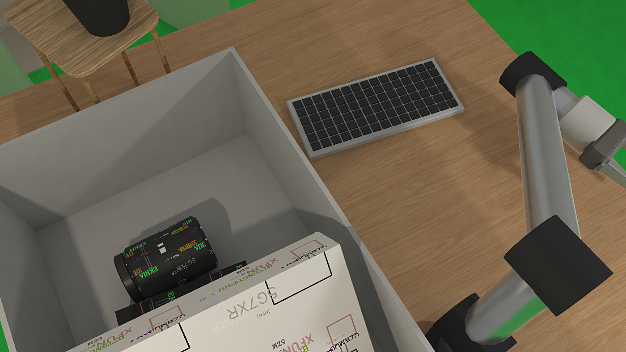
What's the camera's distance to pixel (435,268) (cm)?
about 86.6 cm
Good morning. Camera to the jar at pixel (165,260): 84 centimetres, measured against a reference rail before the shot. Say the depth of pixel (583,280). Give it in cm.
about 55.1 cm
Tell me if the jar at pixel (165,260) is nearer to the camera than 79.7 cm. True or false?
false
